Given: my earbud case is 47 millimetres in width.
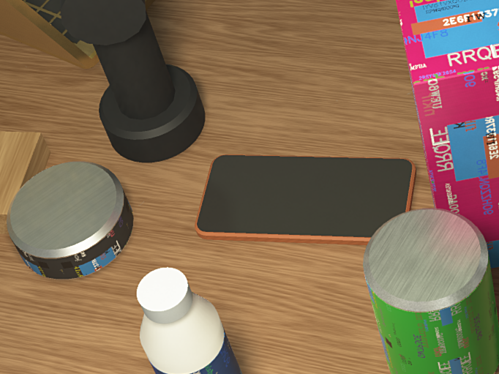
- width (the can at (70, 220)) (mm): 83
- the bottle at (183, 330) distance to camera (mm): 853
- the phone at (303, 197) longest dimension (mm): 151
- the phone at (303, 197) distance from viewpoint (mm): 1036
